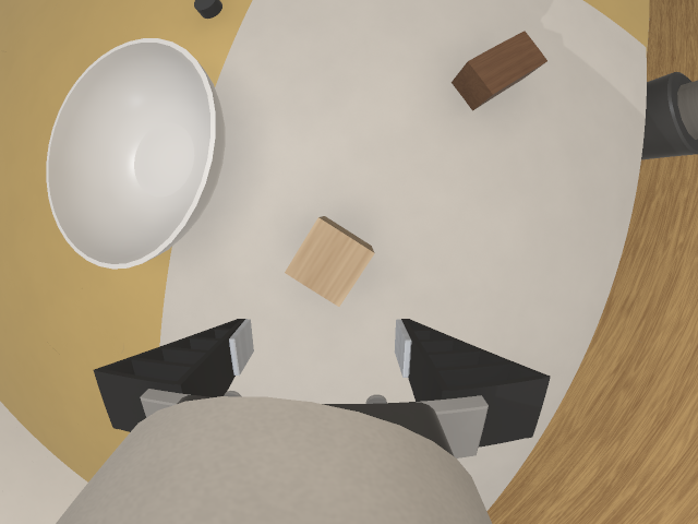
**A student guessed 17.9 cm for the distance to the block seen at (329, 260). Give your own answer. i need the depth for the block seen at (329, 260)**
around 18.8 cm

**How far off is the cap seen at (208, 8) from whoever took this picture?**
around 18.3 cm

